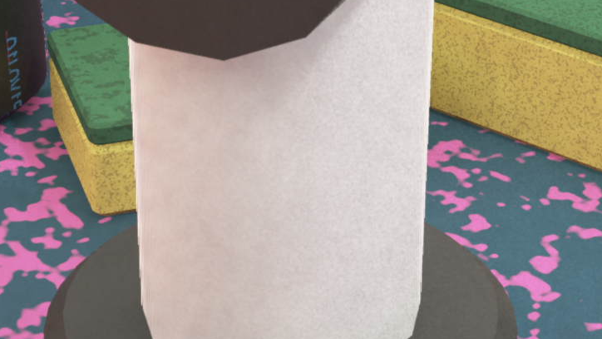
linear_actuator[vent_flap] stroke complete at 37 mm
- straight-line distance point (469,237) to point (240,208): 137 mm.
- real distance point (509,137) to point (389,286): 161 mm.
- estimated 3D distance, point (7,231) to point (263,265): 140 mm.
